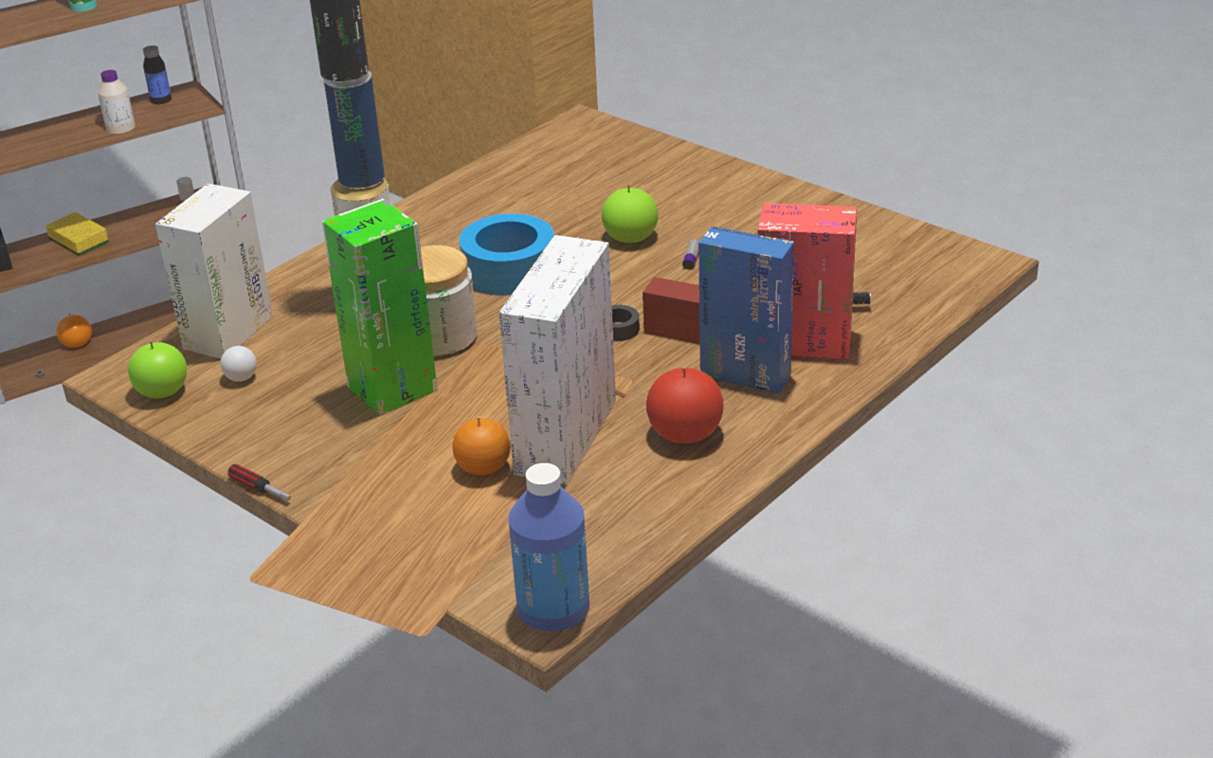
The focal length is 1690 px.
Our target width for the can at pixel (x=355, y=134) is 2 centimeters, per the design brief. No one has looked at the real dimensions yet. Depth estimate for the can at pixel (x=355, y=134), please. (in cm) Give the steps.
True size ≈ 5.3 cm
Opposite edges: (331, 135), (378, 128)
Apparent size = √((378 − 331)² + (135 − 128)²) = 48 px
Distance from the camera = focal length × true size / apparent size = 1690 × 5.3 / 48 = 186.6 cm
